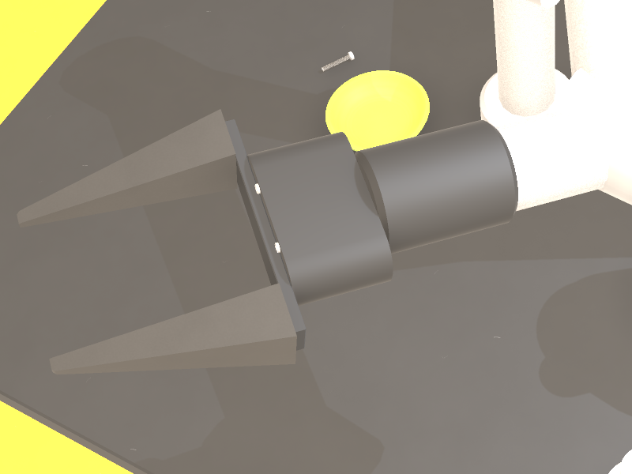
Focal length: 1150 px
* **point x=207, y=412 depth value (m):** 0.868
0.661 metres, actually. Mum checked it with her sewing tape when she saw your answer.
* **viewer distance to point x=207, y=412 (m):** 0.661
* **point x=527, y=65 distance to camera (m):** 0.669
